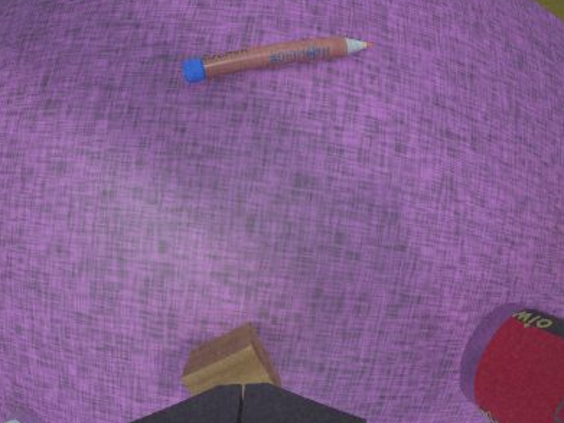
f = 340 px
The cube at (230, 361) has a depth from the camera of 4.3 inches.
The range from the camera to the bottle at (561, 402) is 3.2 inches.
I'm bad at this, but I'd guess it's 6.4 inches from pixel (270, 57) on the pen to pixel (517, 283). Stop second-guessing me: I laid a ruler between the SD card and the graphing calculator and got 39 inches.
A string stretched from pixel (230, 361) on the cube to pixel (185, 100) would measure 4.3 inches.
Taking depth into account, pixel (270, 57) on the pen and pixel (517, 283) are 6.8 inches apart.
